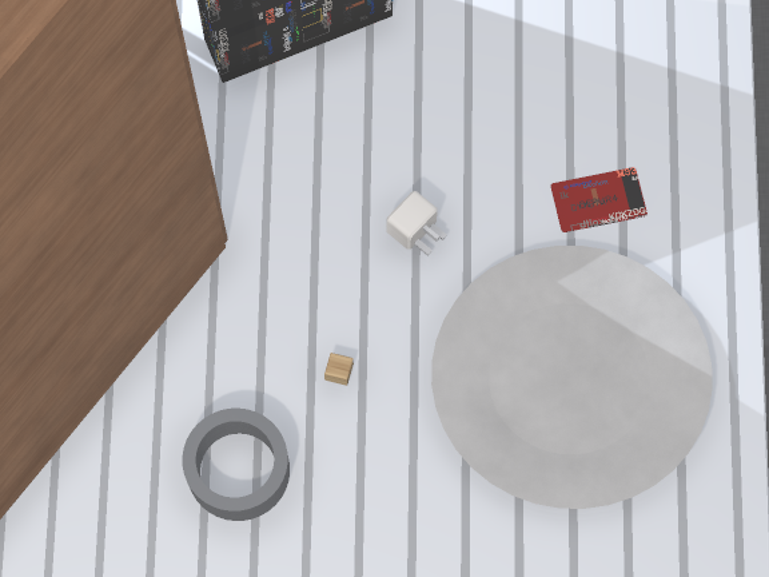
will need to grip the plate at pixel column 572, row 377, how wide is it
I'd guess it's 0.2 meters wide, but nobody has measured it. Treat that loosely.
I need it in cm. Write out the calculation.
Distance ≈ 164.0 cm
Edges: (431, 377), (710, 377)
Apparent size = 710 - 431 = 279 px
Focal length ≈ 1690 px
Actual size = distance · apparent size / focal length = 164.0 · 279 / 1690 = 27.1 cm
